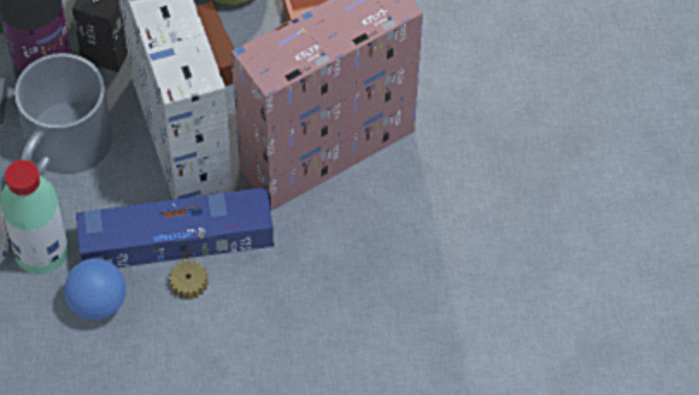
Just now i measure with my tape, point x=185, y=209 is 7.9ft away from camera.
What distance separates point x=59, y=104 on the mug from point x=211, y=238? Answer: 1ft
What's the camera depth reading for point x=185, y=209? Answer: 7.9ft
